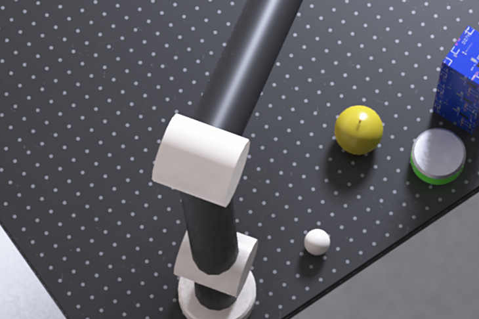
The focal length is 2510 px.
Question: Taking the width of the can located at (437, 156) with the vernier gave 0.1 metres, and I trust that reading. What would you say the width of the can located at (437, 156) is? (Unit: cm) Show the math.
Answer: True size = 10.0 cm (as stated)
No estimate is needed, so the answer is 10.0 cm.
